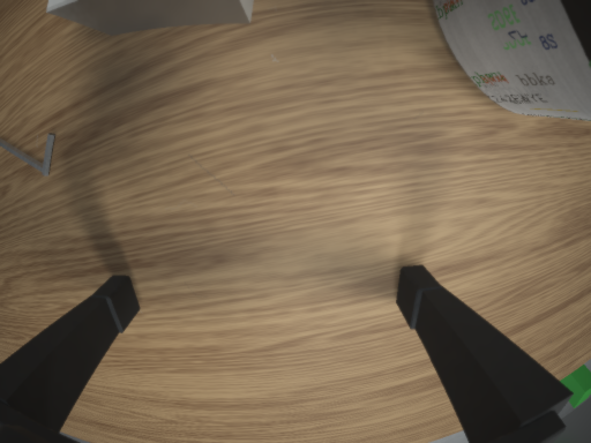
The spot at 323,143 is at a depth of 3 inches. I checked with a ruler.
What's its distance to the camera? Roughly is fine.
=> The stated value is 3 inches.
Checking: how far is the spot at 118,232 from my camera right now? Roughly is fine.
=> 3 inches from the camera.
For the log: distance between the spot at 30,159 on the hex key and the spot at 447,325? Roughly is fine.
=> Straight line: 6 inches.
